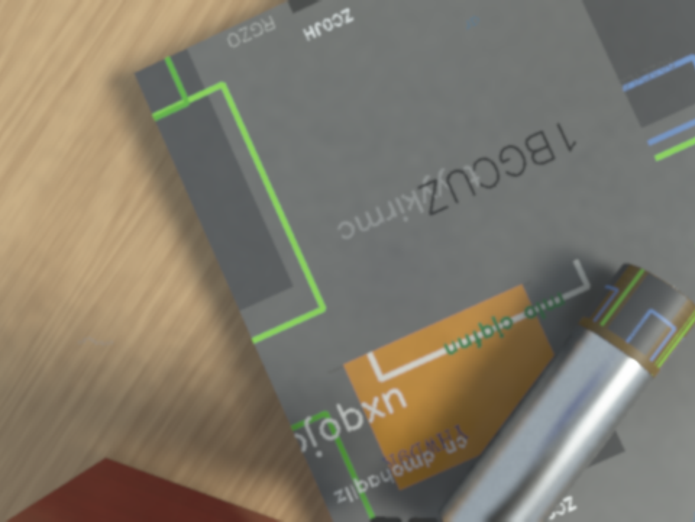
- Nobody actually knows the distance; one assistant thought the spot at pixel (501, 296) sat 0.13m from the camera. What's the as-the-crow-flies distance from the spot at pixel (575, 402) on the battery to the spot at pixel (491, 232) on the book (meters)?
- Approximately 0.041m
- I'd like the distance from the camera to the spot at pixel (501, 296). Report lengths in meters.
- Approximately 0.164m
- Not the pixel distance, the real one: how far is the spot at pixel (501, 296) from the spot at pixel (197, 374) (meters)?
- Approximately 0.074m
